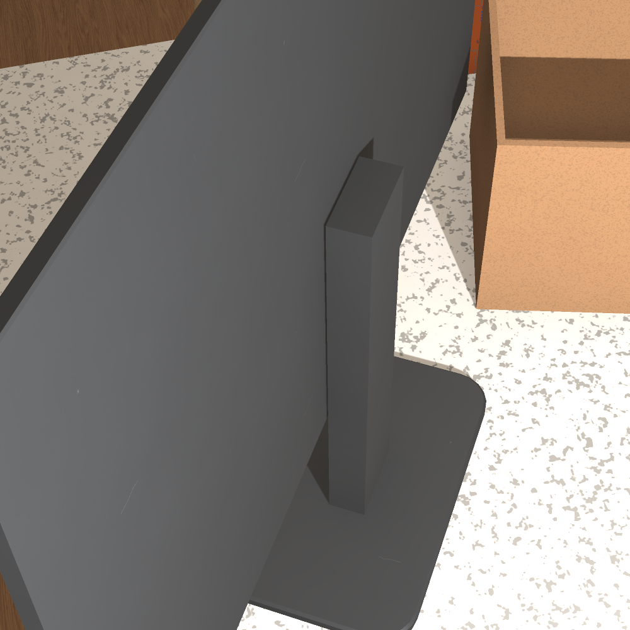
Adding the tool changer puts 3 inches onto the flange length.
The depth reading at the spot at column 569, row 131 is 42 inches.
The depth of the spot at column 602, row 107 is 41 inches.
